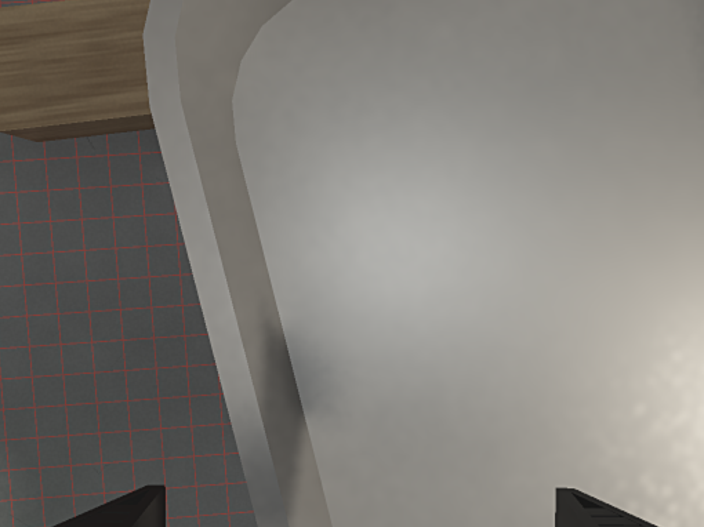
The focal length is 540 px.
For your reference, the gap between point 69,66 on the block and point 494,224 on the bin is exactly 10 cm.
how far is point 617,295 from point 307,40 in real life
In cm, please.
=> It comes to 9.6 cm.
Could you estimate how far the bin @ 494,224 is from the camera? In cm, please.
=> The depth is 12.9 cm.
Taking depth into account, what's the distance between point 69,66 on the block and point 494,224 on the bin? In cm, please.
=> It comes to 10 cm.
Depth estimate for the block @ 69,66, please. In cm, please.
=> The depth is 11.3 cm.
